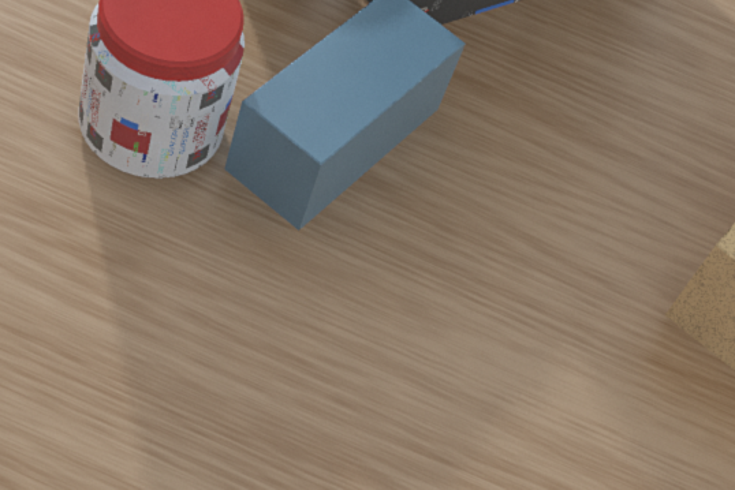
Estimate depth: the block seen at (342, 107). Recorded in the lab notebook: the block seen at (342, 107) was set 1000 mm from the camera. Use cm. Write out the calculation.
Distance from the camera = 100.0 cm (your figure)
Answer: 100.0 cm
